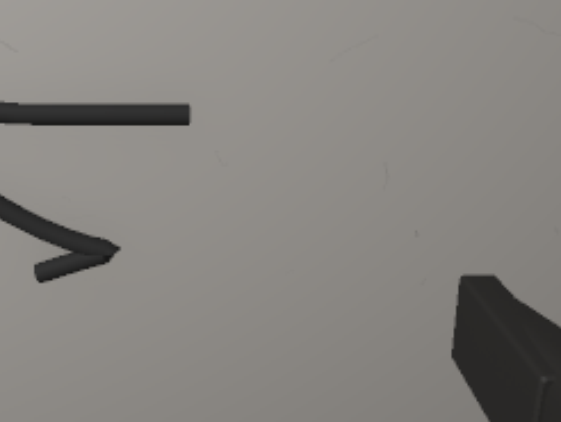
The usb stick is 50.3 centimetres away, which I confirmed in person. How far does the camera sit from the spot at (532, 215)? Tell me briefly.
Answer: The depth is 20.2 centimetres.
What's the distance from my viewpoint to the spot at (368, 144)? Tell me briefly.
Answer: 18.7 centimetres.
